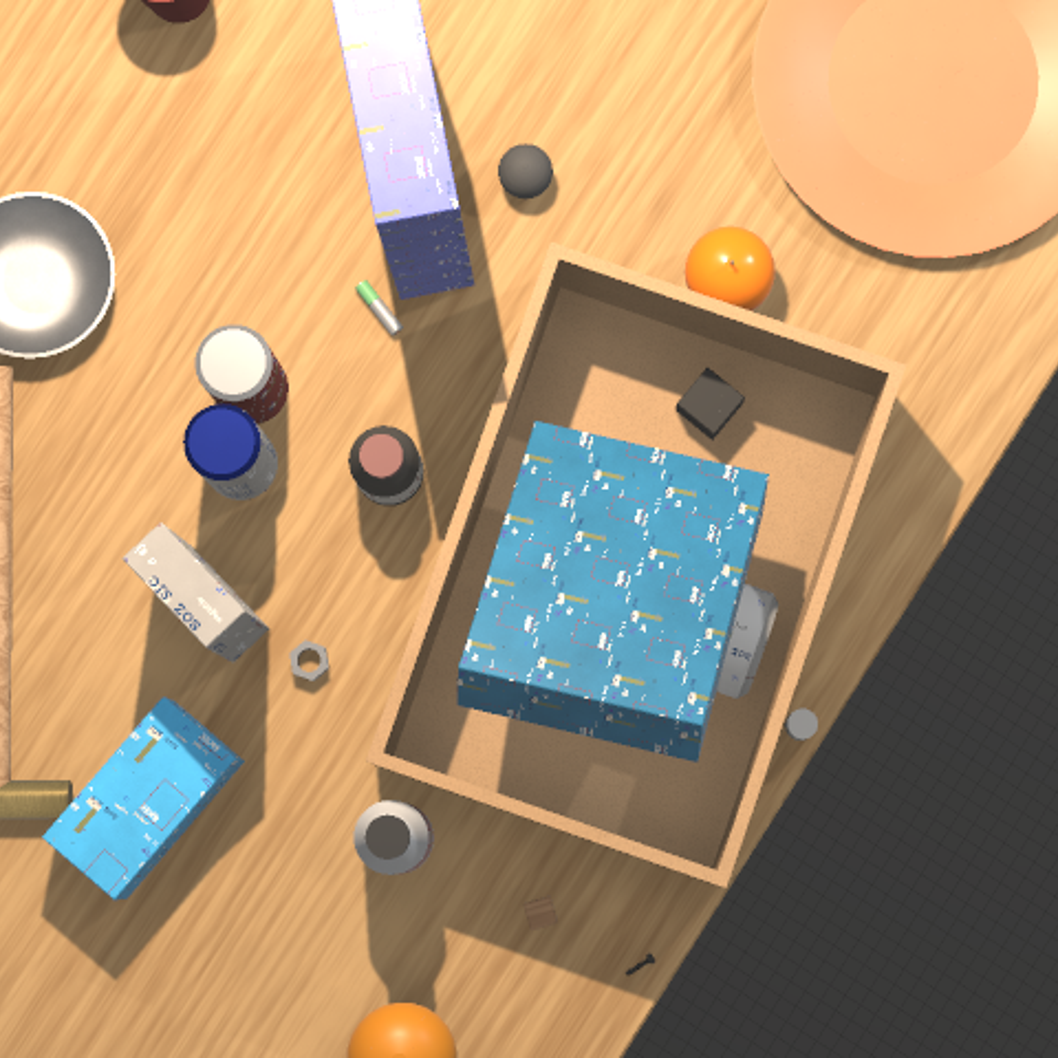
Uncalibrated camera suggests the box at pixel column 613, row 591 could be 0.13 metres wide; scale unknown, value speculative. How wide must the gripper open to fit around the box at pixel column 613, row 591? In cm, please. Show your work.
Depth ≈ 227.4 cm
Edge pixels: (492, 559), (732, 619)
Apparent size = sqrt((732 - 492)^2 + (619 - 559)^2) = 247 px
Focal length ≈ 3360 px
Physical size = depth * apparent size / focal length = 227.4 * 247 / 3360 = 16.7 cm
